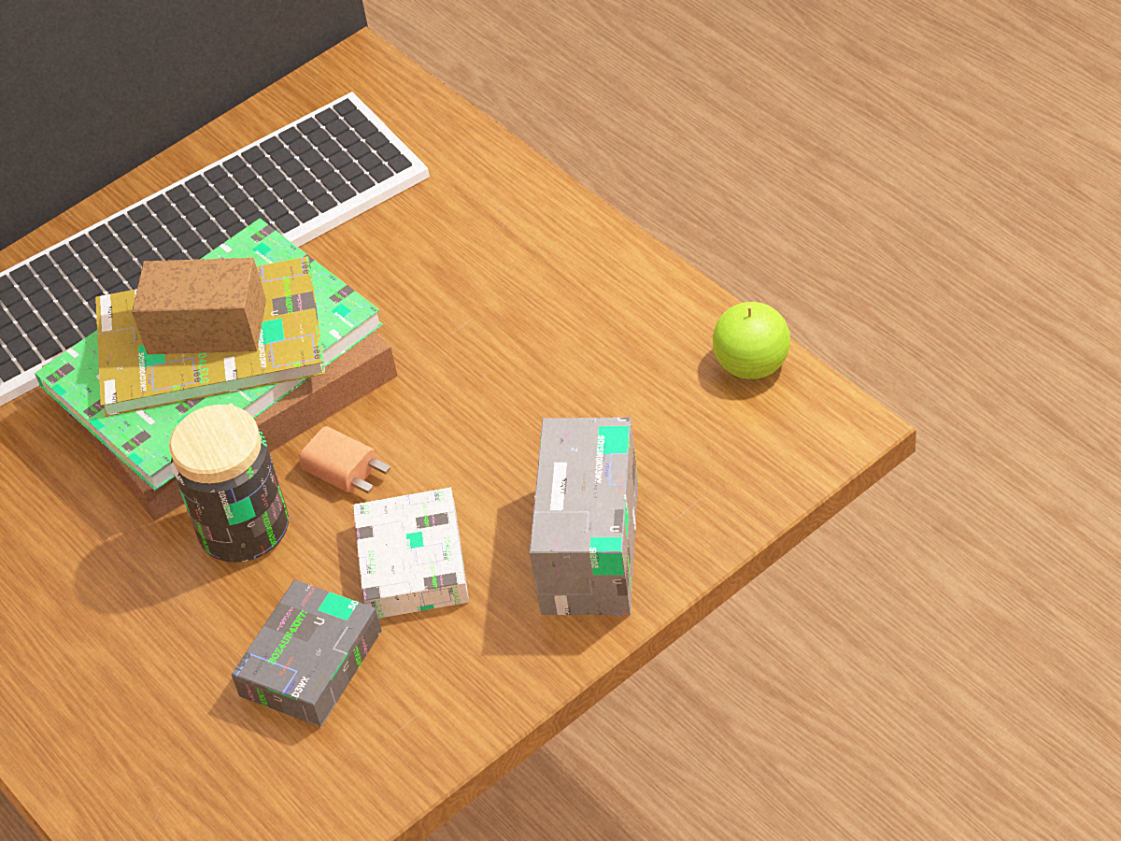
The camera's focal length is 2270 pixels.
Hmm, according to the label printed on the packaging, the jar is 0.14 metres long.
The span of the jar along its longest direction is 0.14 metres.
